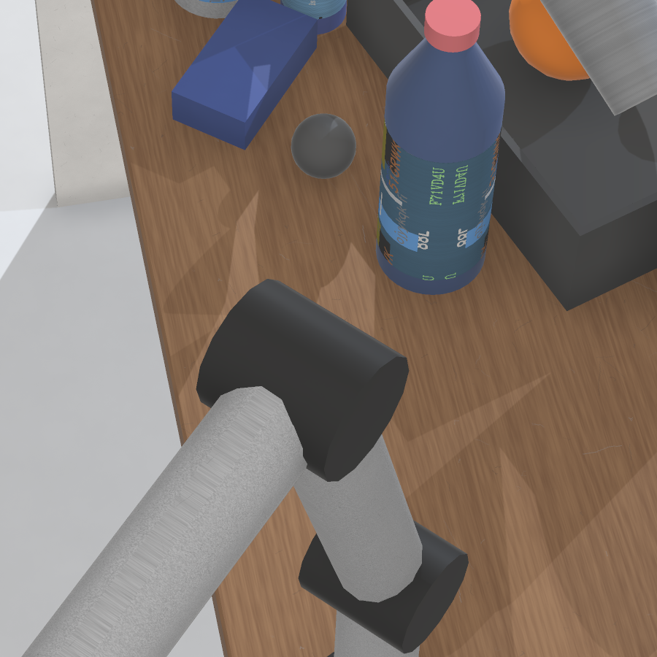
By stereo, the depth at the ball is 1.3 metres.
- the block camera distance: 1.3 metres
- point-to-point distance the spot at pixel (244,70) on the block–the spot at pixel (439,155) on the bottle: 0.2 metres
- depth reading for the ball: 1.3 metres
